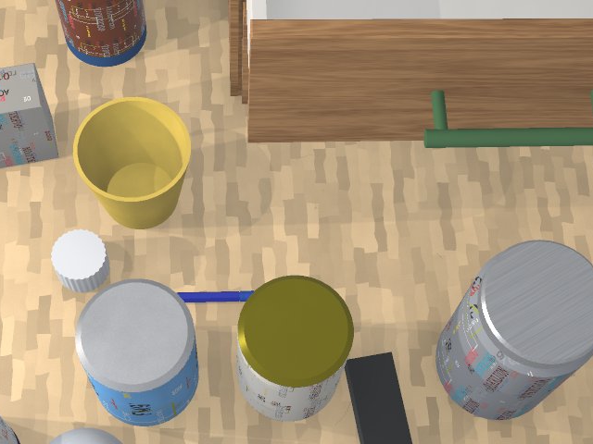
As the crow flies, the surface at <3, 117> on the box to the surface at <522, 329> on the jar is 0.385 metres.
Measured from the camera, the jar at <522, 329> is 0.66 metres away.
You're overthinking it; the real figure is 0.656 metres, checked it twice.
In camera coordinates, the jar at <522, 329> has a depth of 0.656 metres.
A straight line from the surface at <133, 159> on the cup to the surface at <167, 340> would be 0.202 metres long.
